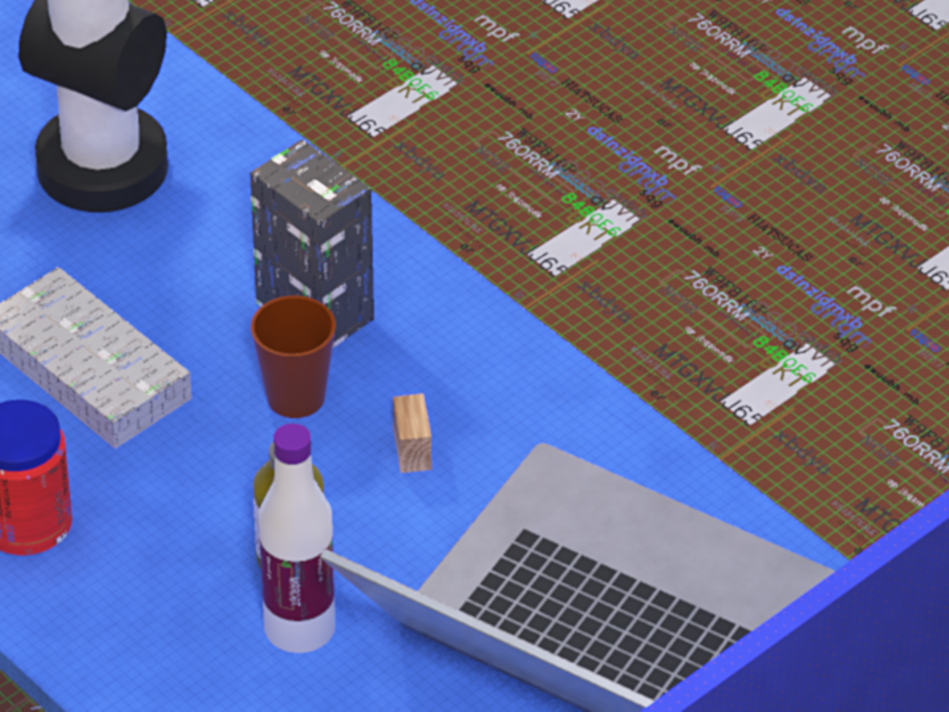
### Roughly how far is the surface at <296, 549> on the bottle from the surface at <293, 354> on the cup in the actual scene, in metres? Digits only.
0.26

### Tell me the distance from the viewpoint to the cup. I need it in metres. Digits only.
3.78

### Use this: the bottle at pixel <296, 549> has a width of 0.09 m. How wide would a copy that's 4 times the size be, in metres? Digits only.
0.36

